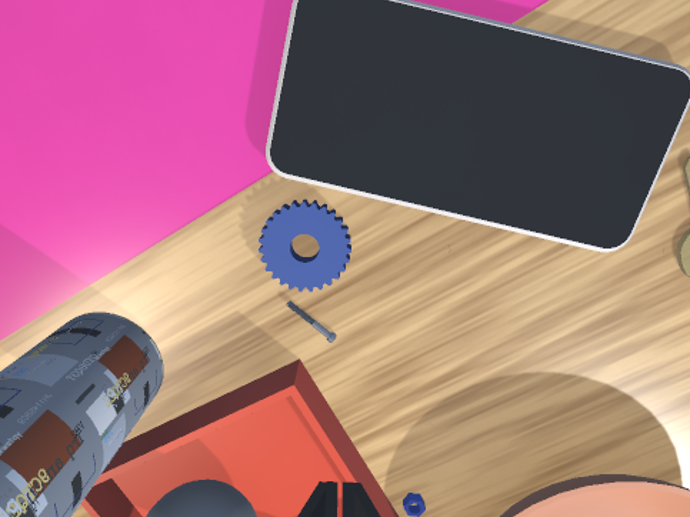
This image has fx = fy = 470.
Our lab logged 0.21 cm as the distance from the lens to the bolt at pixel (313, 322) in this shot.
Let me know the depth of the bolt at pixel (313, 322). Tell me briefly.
I think there's been a mix-up: it looks like 0.209 m, not 0.21 cm.
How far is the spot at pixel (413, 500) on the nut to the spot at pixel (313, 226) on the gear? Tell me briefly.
They're about 0.147 m apart.
